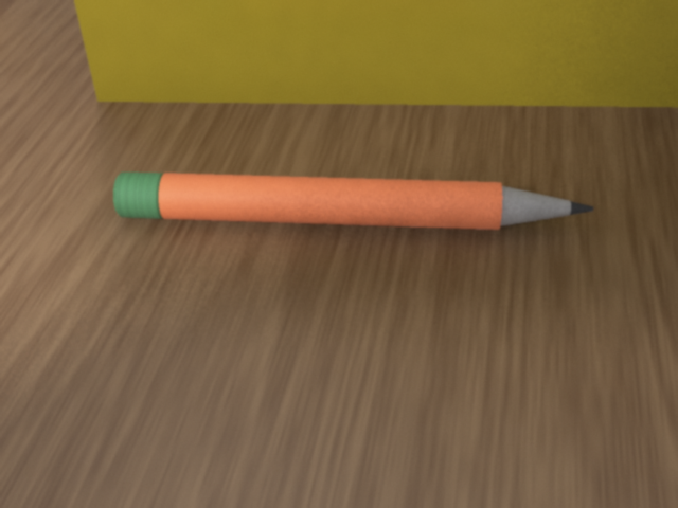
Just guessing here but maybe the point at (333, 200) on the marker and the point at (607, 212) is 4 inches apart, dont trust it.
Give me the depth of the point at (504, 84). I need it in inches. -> 12 inches
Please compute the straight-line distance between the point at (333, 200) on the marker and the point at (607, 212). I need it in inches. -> 3 inches
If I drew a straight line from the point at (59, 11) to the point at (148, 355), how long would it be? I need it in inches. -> 9 inches
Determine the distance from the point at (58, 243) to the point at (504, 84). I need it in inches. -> 6 inches
